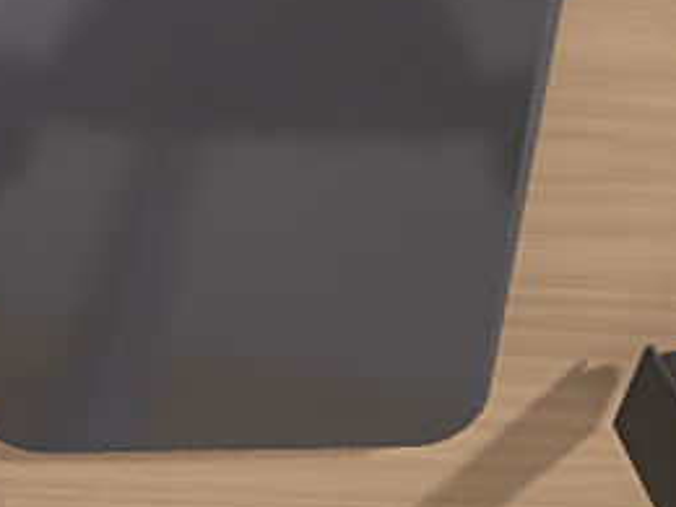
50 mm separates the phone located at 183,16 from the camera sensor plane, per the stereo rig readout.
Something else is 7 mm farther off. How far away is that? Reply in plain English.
Going by the figure you gave, it's 57 mm.

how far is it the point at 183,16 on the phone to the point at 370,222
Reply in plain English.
A string stretched from the point at 183,16 on the phone to the point at 370,222 would measure 24 mm.

